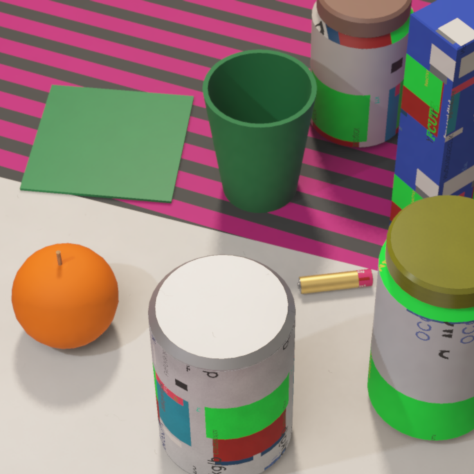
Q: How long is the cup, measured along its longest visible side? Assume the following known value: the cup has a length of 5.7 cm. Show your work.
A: Real size = 5.7 cm (as stated)
So the length is 5.7 cm.
